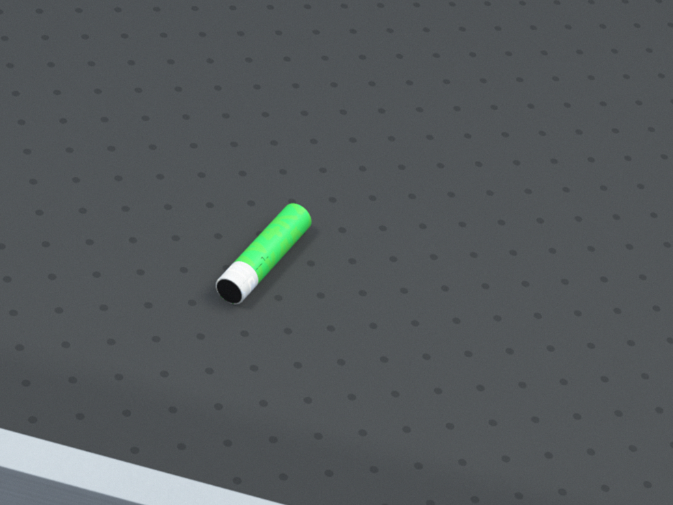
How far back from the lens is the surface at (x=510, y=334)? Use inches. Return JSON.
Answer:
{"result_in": 28}
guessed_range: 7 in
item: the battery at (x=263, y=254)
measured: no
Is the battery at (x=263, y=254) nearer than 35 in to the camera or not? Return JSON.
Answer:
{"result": true}
